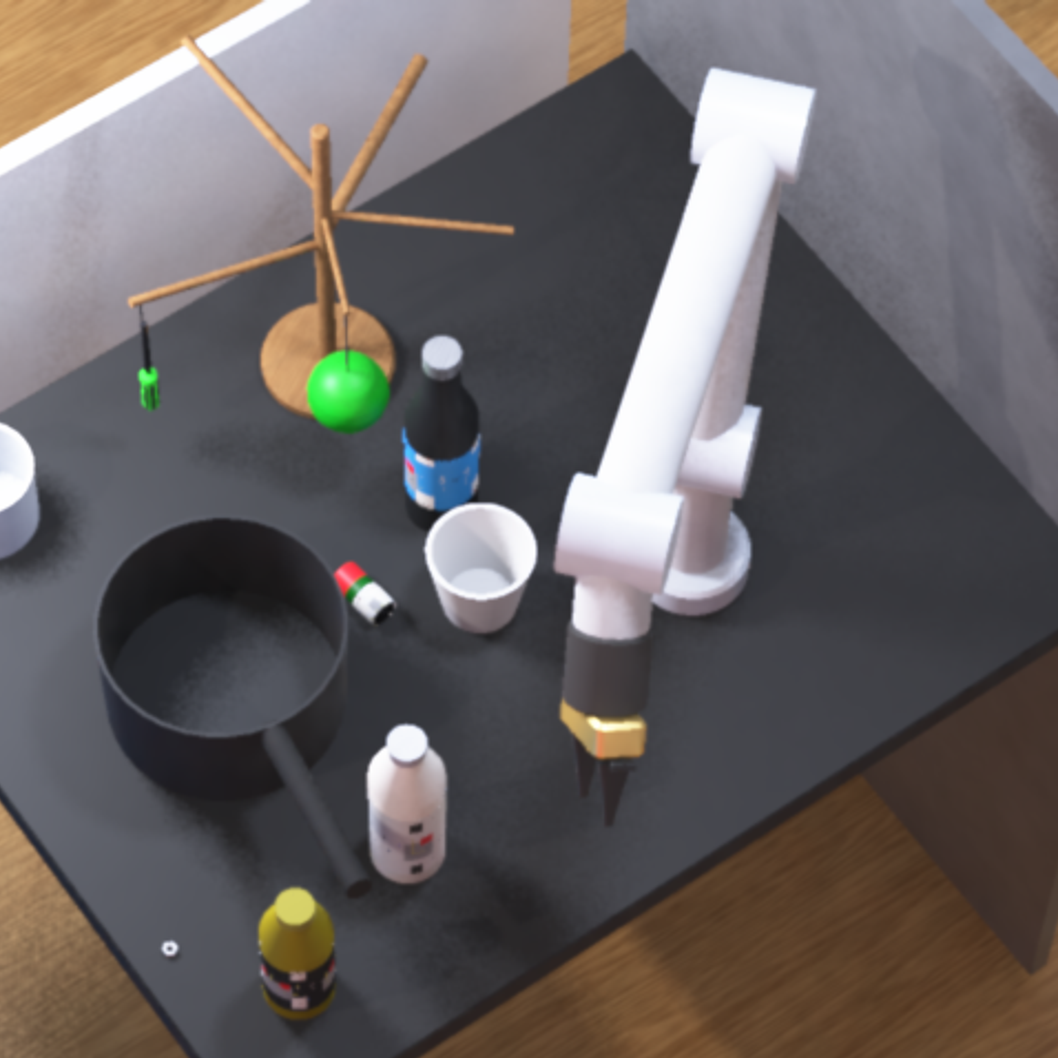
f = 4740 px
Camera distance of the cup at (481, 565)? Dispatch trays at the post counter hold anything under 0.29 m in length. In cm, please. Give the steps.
True span ≈ 8.1 cm
Endpoints: (430, 568), (530, 568)
Span in the image = 530 - 430 = 100 px
Distance from the camera = focal length * true span / span in the image = 4740 * 8.1 / 100 = 383.9 cm
